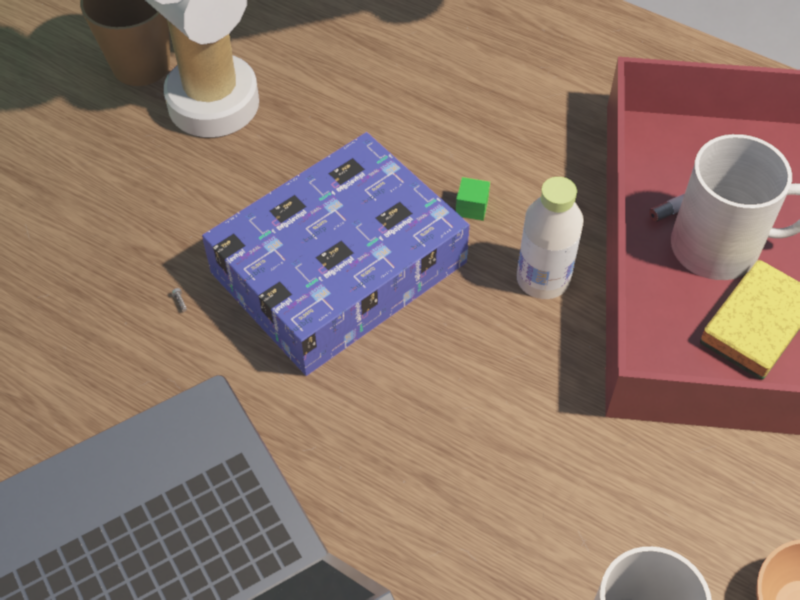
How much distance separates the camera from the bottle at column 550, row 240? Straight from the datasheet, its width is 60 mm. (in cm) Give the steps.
True size = 6.0 cm (given)
Endpoints: (523, 232), (578, 243)
Size in pixels = √((578 − 523)² + (243 − 232)²) = 56 px
Focal length ≈ 1130 px
Distance from the camera = focal length × true size ÷ size in pixels = 1130 × 6.0 ÷ 56 = 121.1 cm
